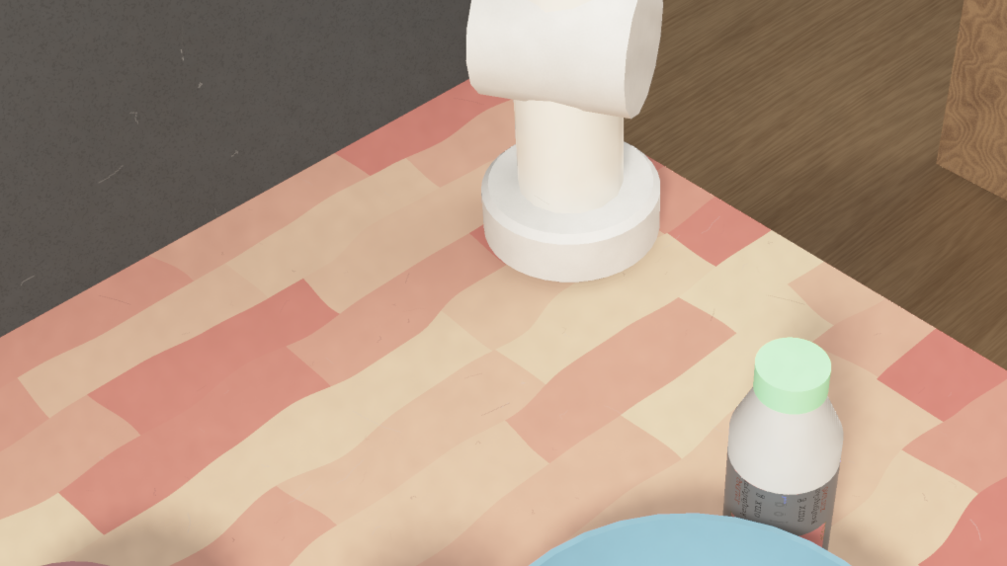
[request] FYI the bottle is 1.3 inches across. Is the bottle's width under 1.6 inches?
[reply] yes
